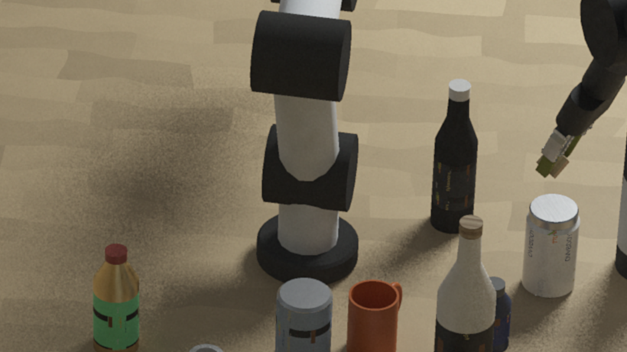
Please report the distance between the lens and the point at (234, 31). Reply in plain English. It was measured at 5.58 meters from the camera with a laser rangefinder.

5.58 meters from the camera.

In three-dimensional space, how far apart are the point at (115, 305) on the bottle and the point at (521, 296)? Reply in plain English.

It comes to 0.53 meters.

